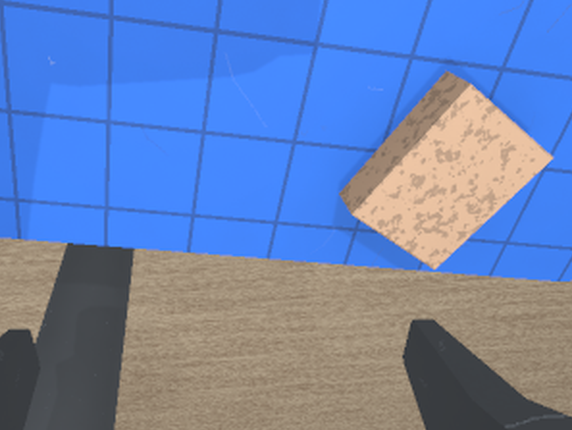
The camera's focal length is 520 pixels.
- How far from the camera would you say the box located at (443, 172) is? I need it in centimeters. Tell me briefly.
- 21.9 cm from the camera.
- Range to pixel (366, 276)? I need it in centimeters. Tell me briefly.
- Close to 145.9 cm.
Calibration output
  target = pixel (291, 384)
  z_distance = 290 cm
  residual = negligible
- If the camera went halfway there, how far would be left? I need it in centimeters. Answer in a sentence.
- It works out to 145 cm.
